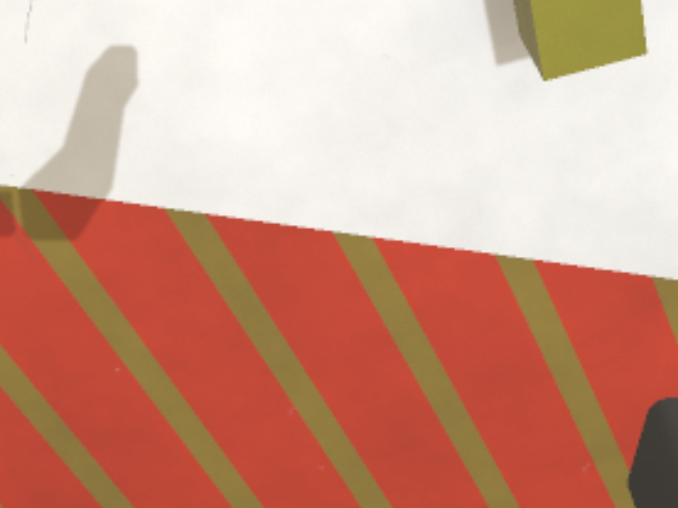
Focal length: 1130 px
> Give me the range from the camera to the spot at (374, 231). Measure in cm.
44.3 cm
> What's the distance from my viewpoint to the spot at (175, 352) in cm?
47.4 cm
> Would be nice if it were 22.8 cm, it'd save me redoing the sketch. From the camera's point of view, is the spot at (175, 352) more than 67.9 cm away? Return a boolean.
false
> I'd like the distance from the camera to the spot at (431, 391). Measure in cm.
50.1 cm
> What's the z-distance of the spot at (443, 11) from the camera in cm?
38.9 cm
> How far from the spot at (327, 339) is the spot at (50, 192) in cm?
13.2 cm
